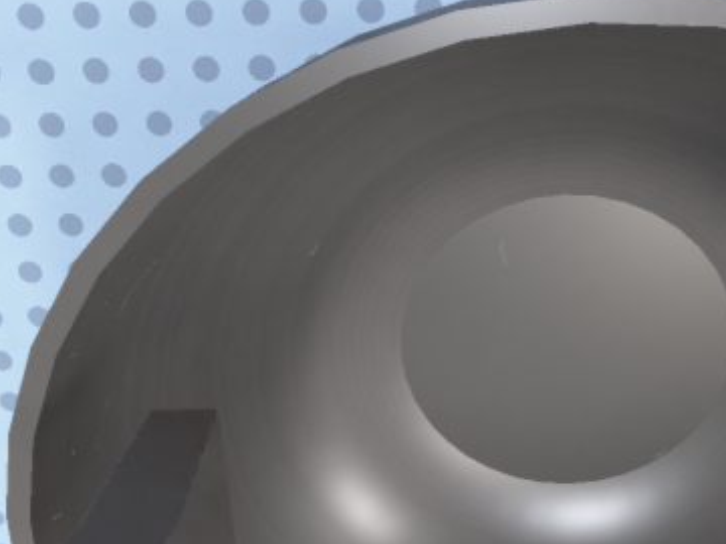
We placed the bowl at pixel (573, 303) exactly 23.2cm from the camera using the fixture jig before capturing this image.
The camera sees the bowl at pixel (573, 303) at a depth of 23.2cm.
